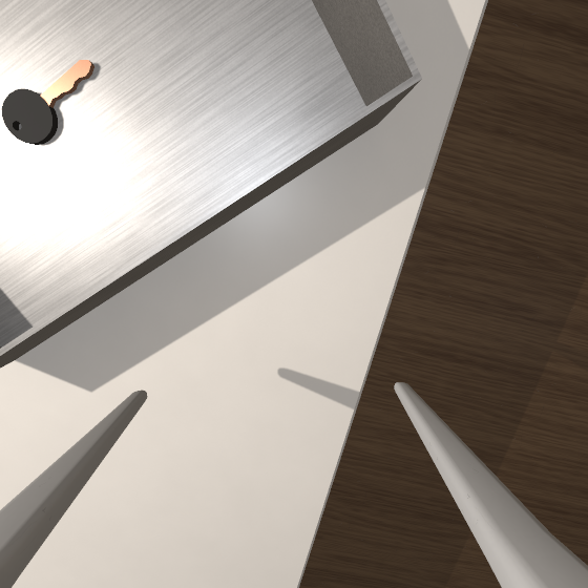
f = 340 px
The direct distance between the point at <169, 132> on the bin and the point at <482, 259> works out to 34 in.
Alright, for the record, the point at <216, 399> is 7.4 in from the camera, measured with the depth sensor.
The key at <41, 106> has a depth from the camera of 5.8 in.
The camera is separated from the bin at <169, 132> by 6 in.
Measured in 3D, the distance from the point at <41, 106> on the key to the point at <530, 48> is 37.2 in.
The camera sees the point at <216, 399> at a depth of 7.4 in.
